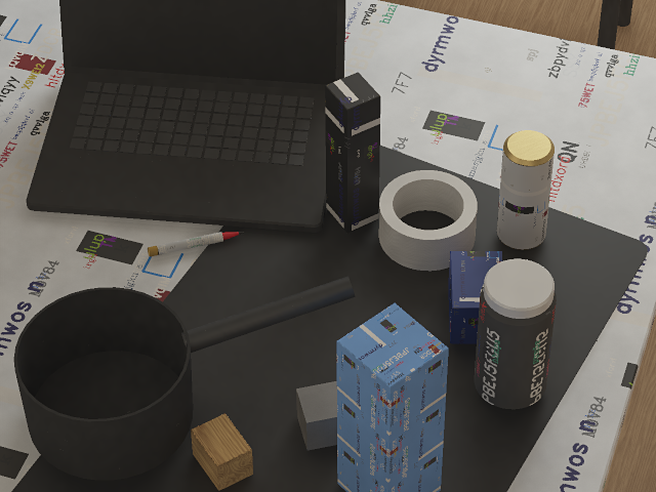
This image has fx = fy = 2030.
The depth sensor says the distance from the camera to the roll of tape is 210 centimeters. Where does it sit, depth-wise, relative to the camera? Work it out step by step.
Distance ~ 210.0 cm (from the question)
There's nothing to calculate: the depth is 210.0 cm.
